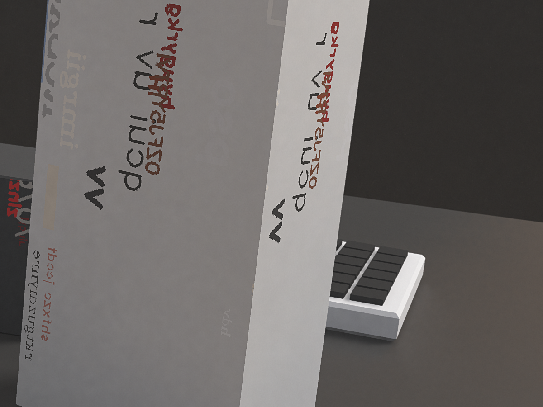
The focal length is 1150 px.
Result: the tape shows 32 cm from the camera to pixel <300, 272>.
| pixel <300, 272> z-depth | 32 cm. |
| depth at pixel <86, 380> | 32.8 cm. |
